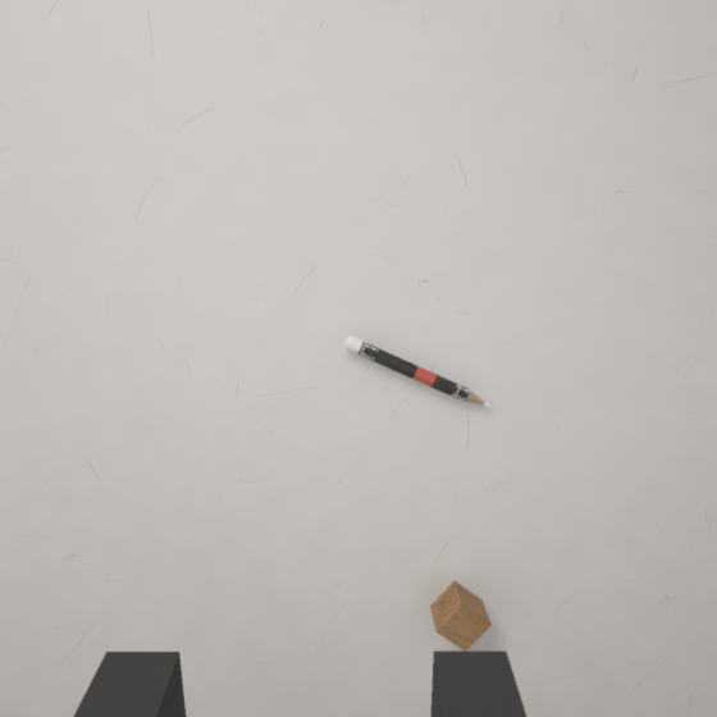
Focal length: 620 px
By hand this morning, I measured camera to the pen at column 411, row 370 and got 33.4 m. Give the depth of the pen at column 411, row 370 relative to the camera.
It looks closer to 33.4 cm, so I'd double-check that 33.4 m.
